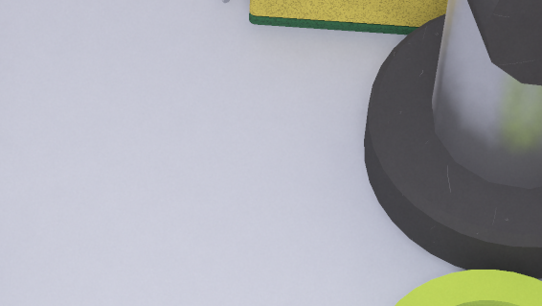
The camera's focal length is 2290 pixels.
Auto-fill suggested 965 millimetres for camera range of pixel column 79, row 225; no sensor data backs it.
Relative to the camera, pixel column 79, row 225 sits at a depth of 1066 millimetres.
